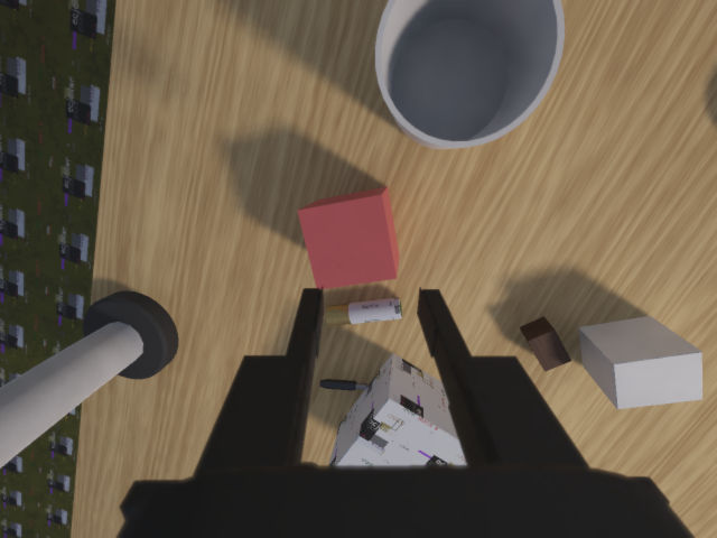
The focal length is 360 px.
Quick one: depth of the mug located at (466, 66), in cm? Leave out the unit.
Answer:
25
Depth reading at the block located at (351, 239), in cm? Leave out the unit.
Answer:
24
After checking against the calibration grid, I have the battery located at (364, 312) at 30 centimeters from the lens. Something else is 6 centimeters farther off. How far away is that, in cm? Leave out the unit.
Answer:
36
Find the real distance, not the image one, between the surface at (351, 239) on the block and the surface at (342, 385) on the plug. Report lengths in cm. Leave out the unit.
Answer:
16
